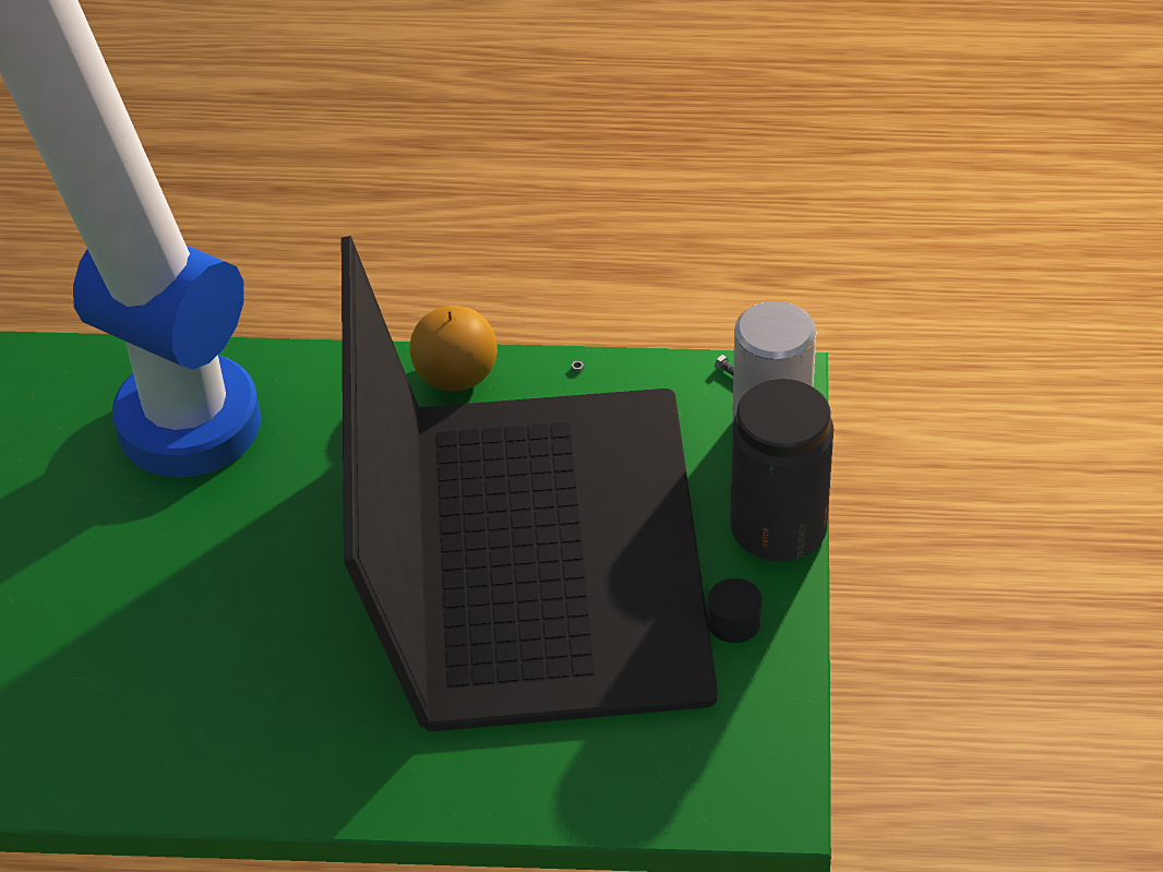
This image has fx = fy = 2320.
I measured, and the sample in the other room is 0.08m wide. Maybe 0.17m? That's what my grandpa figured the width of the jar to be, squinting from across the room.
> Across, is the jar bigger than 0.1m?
no
